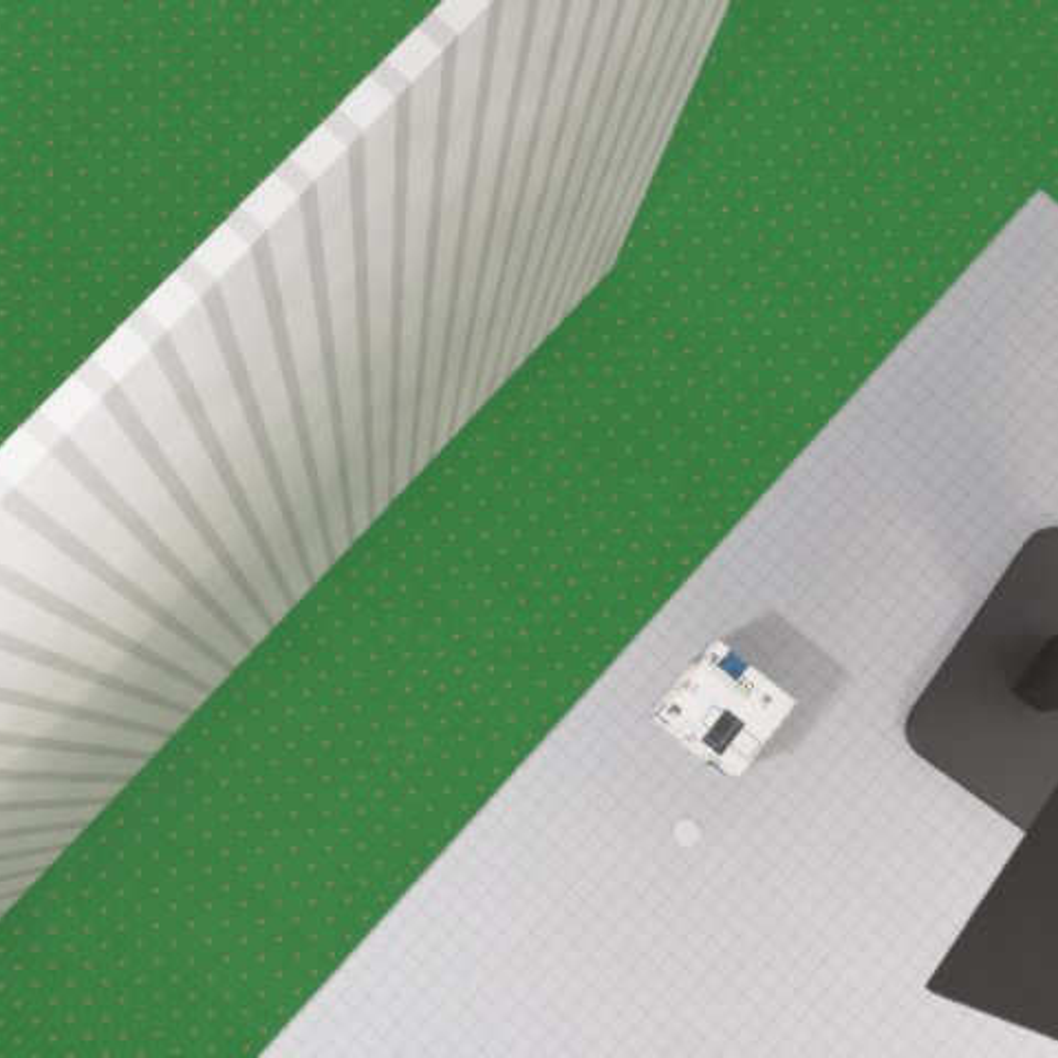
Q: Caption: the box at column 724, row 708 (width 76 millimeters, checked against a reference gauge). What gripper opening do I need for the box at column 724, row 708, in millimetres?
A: 76 millimeters.
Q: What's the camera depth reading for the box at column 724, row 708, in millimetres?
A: 1136 millimeters.
